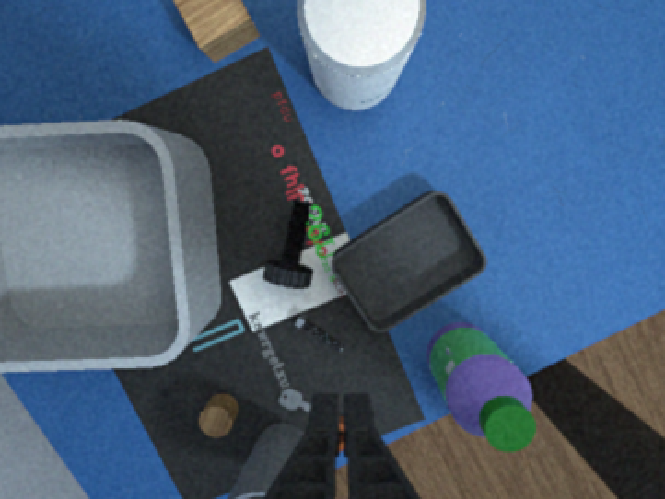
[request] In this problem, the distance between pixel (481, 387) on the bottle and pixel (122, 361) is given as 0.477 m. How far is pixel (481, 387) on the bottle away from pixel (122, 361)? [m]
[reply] 0.477
